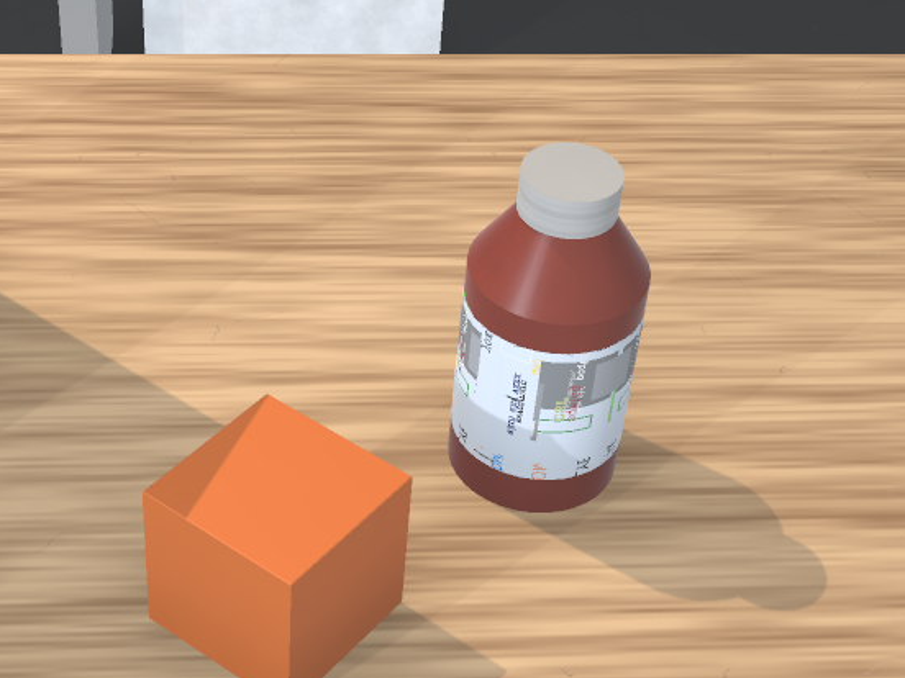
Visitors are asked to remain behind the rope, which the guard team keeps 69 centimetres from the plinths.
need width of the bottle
roughly 5 centimetres
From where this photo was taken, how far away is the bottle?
roughly 54 centimetres
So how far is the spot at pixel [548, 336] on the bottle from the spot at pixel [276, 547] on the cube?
roughly 11 centimetres
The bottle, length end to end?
roughly 12 centimetres
